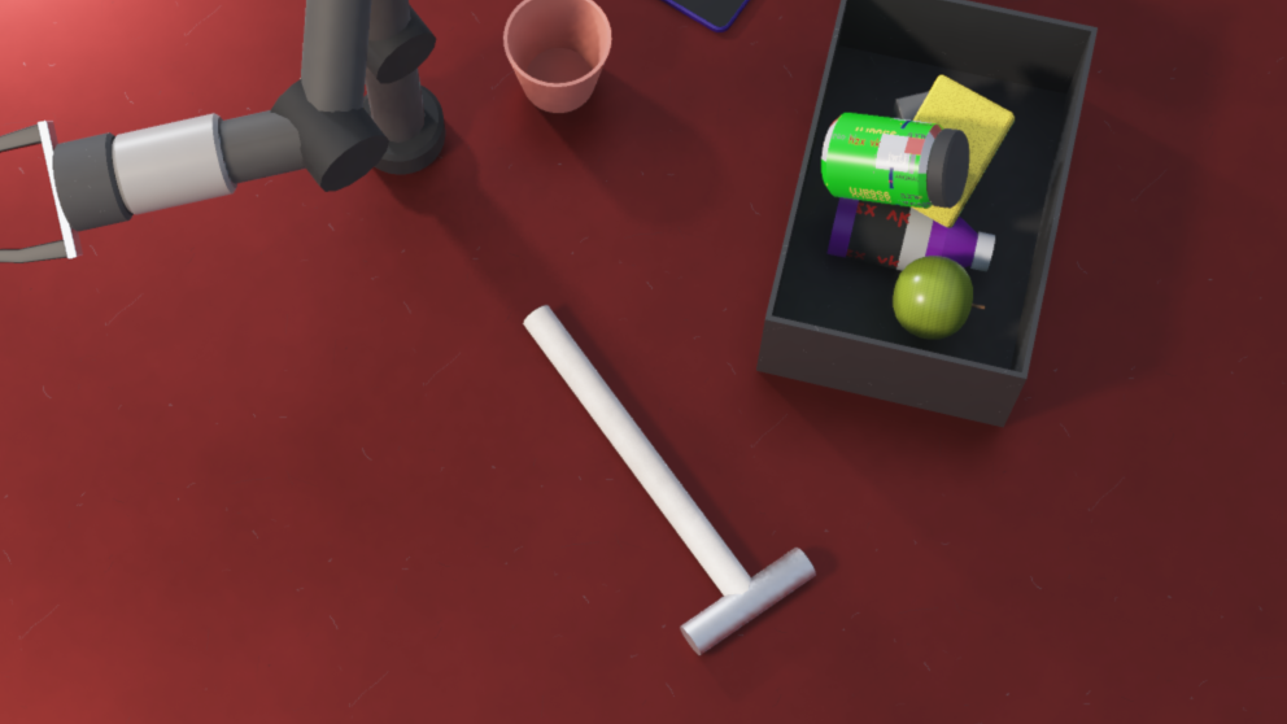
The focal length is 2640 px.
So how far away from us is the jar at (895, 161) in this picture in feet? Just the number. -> 6.6
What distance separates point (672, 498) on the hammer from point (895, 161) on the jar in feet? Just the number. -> 1
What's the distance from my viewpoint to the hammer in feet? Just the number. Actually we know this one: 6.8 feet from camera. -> 6.8
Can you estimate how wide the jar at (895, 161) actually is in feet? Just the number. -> 0.2
